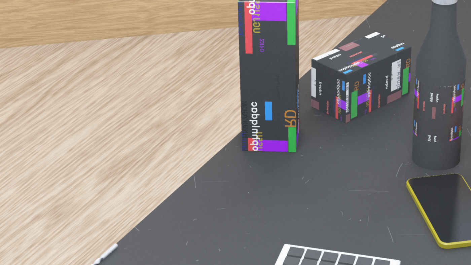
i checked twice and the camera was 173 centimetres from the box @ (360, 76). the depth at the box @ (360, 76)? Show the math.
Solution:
Depth ~ 173.0 cm (as stated)
So the depth is 173.0 cm.
